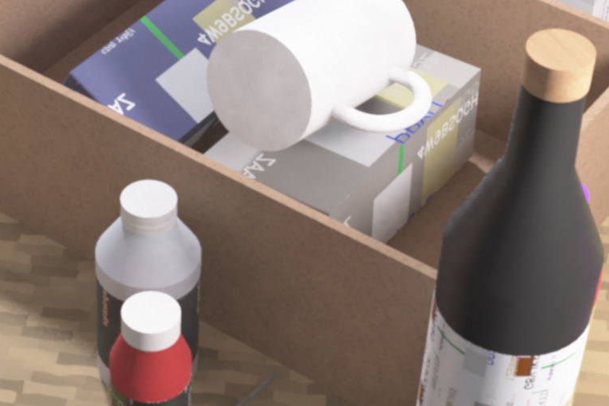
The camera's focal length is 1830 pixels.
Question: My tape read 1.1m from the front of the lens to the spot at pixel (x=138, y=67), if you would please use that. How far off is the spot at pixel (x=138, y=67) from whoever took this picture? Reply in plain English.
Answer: That's 1.1m.

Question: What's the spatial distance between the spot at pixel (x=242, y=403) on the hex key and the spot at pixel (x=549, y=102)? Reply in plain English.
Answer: 0.308m

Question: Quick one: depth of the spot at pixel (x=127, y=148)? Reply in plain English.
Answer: 1.012m from the camera.

